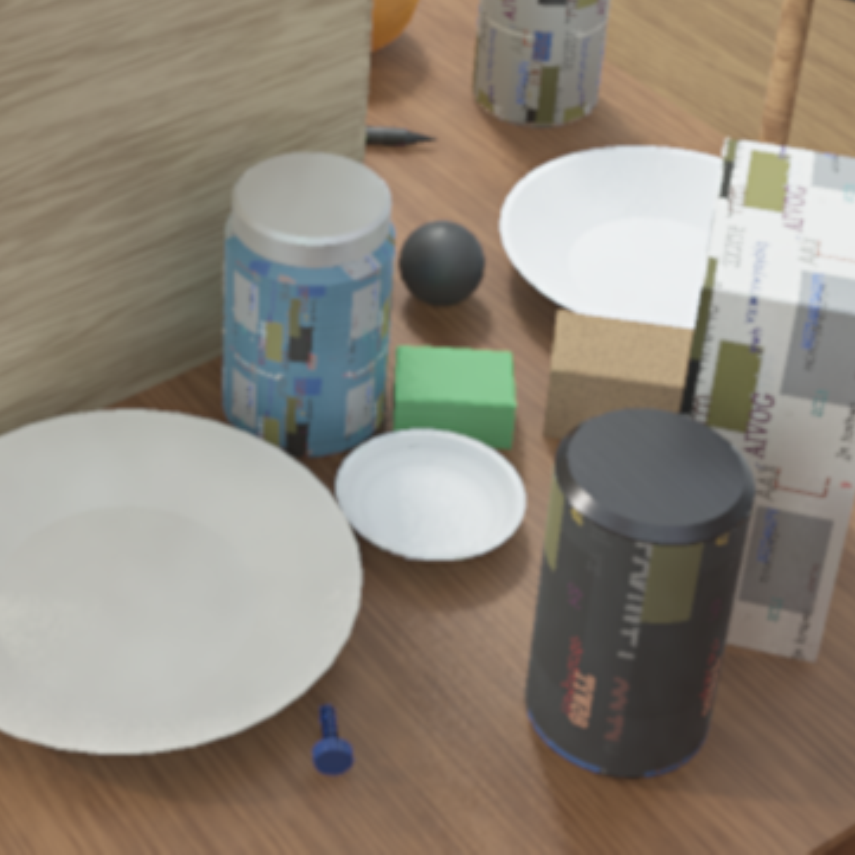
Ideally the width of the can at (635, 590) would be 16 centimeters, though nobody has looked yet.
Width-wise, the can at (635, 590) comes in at 6 centimeters.
